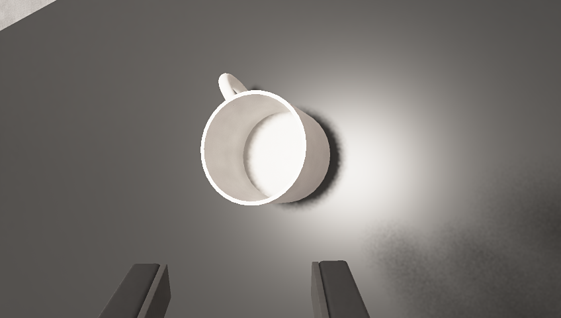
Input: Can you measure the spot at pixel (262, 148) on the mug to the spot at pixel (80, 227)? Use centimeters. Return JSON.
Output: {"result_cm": 25.3}
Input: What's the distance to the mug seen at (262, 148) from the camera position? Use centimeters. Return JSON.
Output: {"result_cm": 38.6}
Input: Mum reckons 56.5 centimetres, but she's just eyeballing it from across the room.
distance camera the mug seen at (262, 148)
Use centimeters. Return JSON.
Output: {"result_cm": 38.6}
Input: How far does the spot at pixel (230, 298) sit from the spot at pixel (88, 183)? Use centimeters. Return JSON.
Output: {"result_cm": 22.4}
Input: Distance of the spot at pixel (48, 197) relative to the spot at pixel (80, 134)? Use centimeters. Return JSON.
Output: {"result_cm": 9.1}
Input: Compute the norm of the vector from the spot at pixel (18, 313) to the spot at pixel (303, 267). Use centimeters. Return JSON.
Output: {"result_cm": 38.6}
